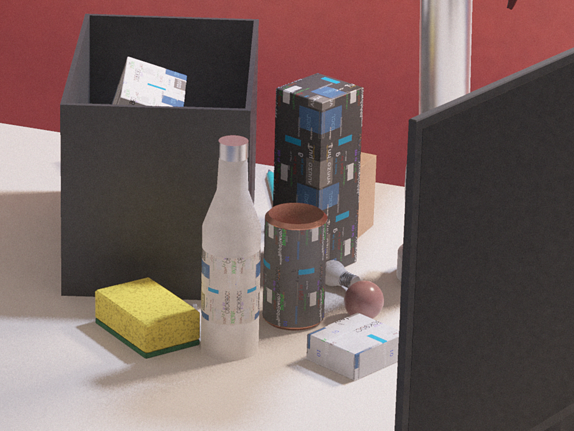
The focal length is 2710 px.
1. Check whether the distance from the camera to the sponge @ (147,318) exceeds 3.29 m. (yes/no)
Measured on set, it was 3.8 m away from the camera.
yes
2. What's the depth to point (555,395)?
3.4 m
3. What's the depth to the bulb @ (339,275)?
4.02 m
